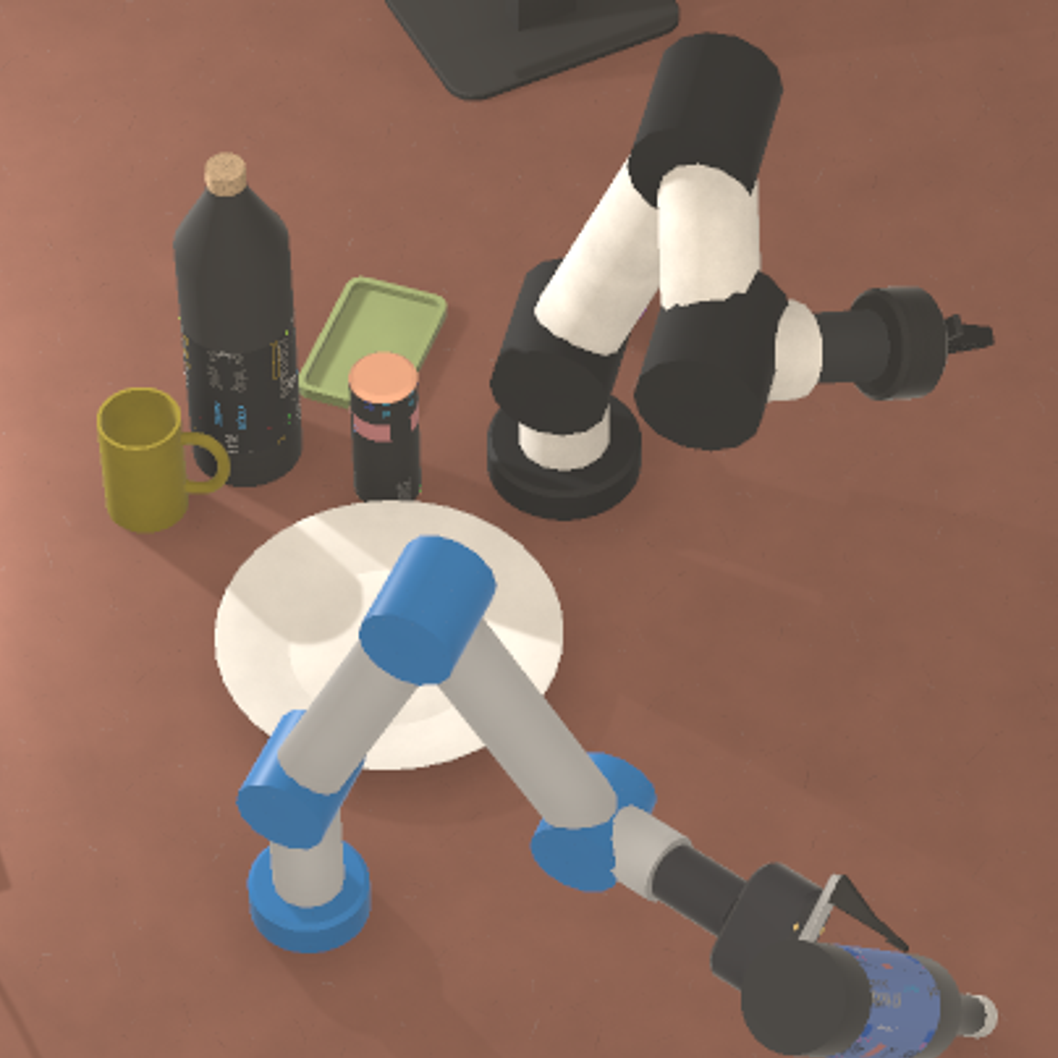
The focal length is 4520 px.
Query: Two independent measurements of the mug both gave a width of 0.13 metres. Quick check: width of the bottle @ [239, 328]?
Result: about 0.11 metres
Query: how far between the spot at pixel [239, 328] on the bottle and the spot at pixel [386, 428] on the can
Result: about 0.18 metres
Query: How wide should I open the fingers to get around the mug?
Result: 0.13 metres
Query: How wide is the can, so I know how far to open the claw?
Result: about 0.07 metres
